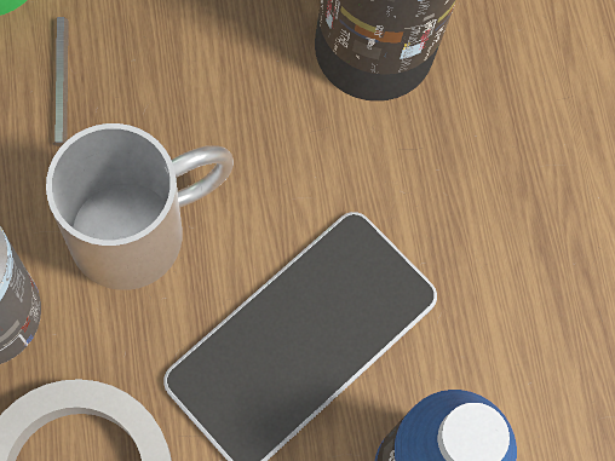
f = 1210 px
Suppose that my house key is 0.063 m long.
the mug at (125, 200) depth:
0.72 m
